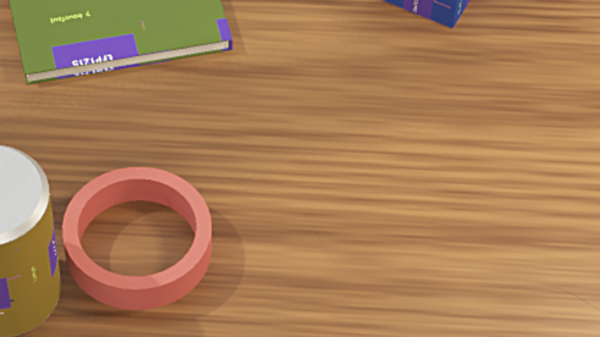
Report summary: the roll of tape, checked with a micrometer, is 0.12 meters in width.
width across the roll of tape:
0.12 meters
